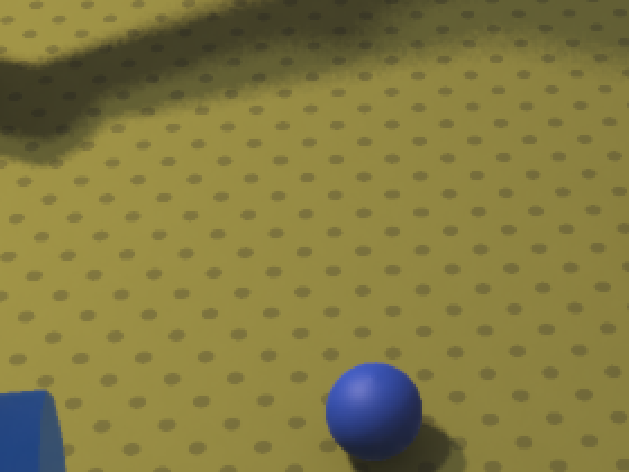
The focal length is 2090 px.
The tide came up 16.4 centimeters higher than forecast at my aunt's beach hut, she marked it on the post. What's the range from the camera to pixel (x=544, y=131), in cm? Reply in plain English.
I'd say 102.7 centimeters.
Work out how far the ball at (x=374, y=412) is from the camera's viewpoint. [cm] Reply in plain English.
It's about 83.9 centimeters away.
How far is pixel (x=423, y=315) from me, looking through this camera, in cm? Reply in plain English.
Roughly 93 centimeters.
